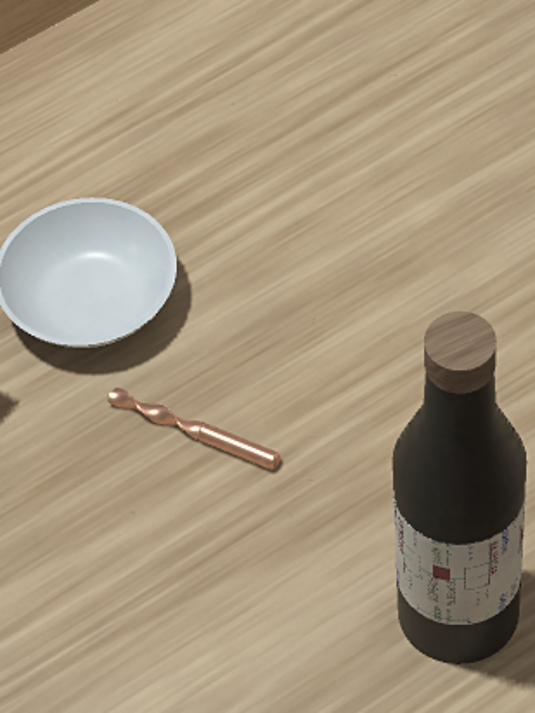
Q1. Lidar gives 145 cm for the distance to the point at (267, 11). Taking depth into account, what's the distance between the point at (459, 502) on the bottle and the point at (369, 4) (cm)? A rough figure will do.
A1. I get 45 cm.

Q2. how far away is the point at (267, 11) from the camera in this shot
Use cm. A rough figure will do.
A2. 145 cm from the camera.

